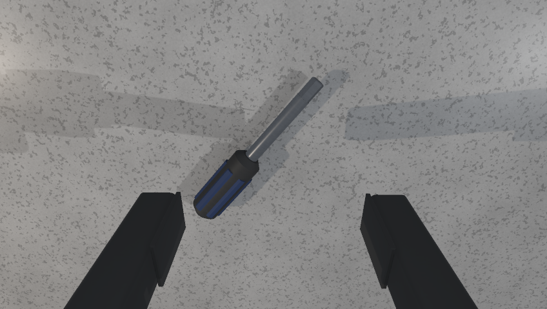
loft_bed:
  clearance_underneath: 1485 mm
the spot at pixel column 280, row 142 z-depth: 162 mm
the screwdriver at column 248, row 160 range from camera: 152 mm
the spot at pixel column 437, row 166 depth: 168 mm
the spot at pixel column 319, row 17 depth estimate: 135 mm
